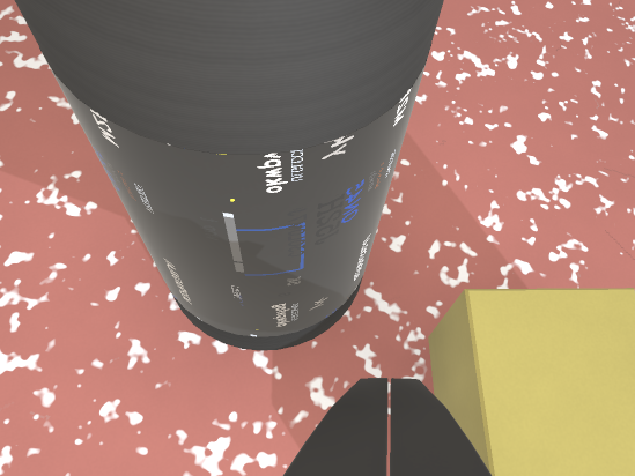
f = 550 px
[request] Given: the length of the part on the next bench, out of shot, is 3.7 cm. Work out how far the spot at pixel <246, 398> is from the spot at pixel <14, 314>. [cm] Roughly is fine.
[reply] 7
